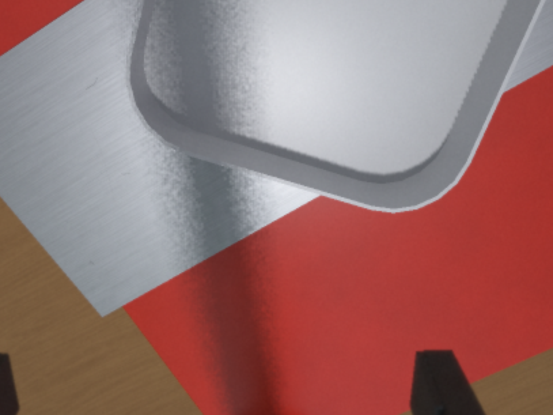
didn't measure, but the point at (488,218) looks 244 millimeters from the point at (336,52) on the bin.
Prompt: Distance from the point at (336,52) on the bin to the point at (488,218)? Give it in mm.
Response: 182

